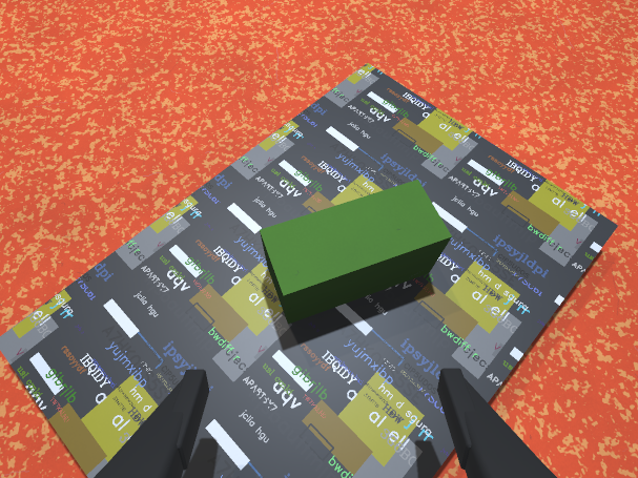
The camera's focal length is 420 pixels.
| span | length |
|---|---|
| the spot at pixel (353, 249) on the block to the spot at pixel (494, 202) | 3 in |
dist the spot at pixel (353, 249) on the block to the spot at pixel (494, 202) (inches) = 3
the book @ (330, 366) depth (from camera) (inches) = 5
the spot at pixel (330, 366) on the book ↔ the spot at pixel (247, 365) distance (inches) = 1
